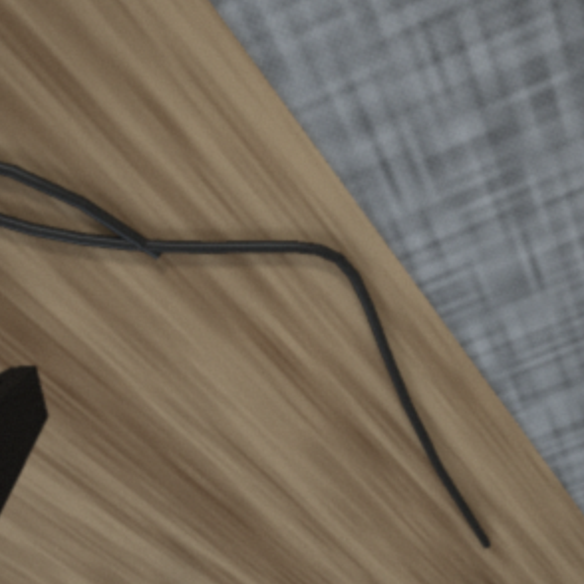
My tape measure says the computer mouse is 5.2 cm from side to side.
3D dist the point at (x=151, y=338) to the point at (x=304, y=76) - 9.7 cm
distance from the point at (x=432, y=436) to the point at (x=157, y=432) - 9.8 cm
